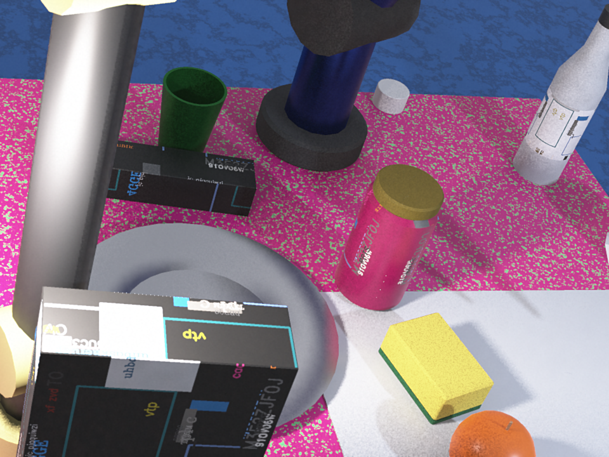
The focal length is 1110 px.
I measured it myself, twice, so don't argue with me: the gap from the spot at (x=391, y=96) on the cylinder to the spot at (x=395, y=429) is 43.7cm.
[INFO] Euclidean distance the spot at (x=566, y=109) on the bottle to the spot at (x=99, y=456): 64.8cm
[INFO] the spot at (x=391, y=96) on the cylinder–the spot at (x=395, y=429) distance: 43.7cm
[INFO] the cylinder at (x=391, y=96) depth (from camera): 118.9cm
